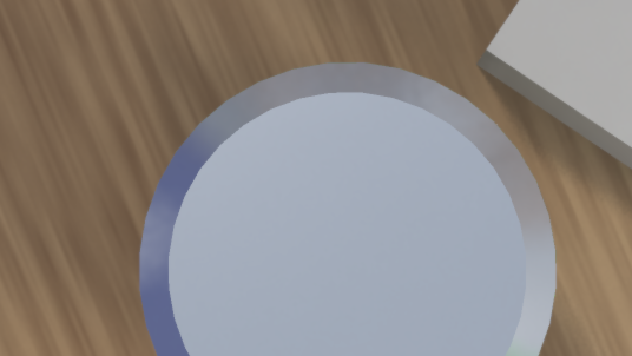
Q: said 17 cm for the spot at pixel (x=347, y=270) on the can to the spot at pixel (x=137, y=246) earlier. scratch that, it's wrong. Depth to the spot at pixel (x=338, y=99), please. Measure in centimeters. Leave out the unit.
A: 33.2
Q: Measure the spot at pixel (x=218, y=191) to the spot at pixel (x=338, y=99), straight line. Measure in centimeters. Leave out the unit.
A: 1.9
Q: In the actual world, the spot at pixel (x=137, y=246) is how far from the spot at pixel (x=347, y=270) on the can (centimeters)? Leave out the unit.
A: 13.9
